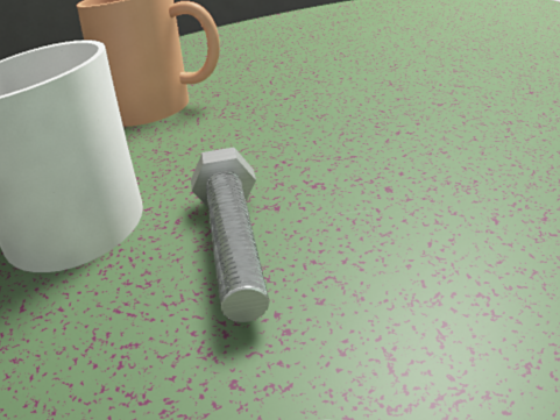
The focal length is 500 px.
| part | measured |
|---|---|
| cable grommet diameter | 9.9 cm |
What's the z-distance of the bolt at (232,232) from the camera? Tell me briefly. The bolt at (232,232) sits about 22 cm away.
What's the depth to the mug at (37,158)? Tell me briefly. Estimated at 21.1 cm.
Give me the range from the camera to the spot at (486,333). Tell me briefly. About 18.9 cm from the camera.
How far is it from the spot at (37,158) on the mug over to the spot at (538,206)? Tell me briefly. About 26.4 cm apart.
